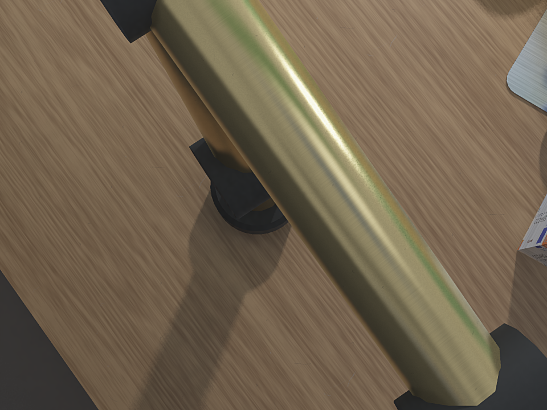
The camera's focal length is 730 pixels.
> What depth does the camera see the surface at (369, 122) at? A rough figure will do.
59 centimetres
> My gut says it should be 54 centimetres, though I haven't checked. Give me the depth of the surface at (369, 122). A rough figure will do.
59 centimetres
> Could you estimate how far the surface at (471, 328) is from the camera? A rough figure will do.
29 centimetres
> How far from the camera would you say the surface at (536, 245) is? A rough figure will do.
54 centimetres
